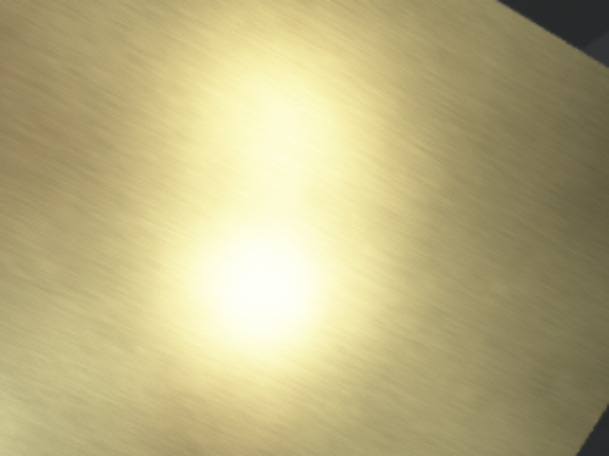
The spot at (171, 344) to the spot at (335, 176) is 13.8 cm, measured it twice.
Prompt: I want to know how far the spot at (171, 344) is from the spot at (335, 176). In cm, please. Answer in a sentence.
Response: It comes to 13.8 cm.

